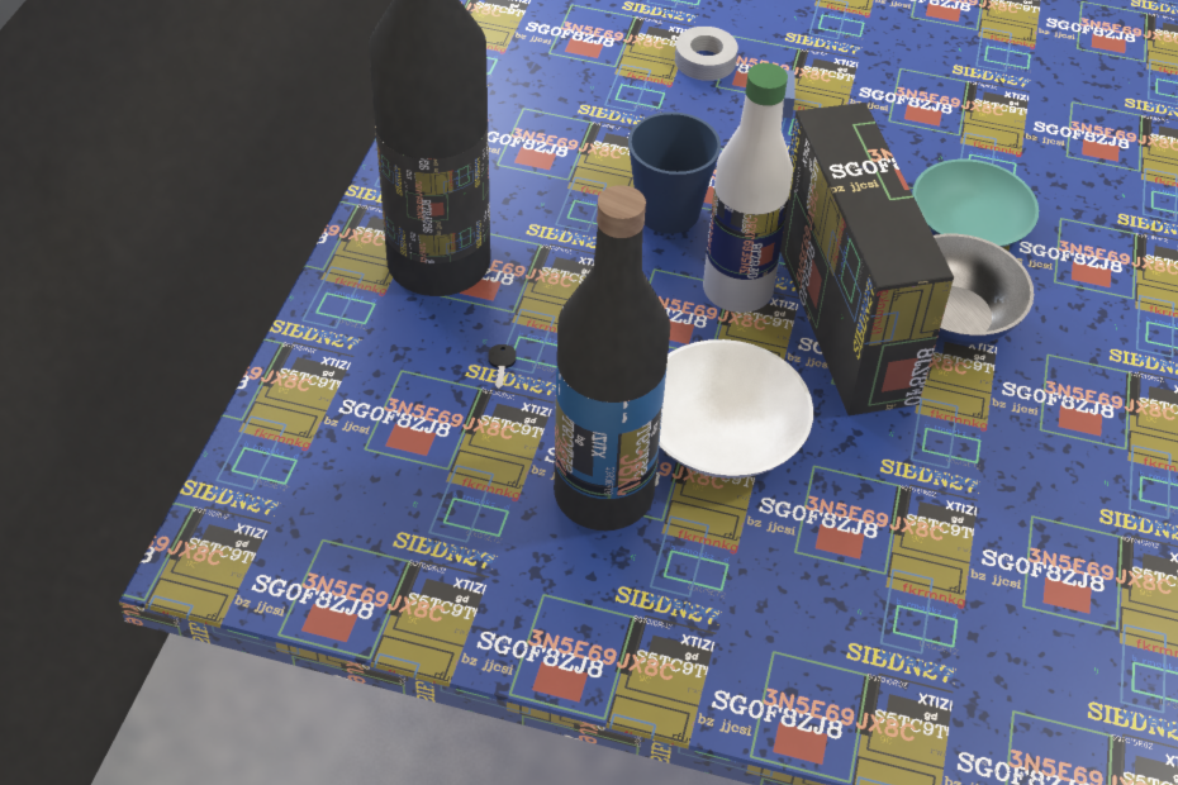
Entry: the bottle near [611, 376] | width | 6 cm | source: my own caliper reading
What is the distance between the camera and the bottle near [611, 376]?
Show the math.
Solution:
Physical size: about 6.0 cm (given)
Edge pixels: (558, 355), (666, 359)
Apparent size = sqrt((666 - 558)^2 + (359 - 355)^2) = 108 px
Focal length: about 1630 px
Distance from the camera = focal length * physical size / apparent size = 1630 * 6.0 / 108 = 90.6 cm
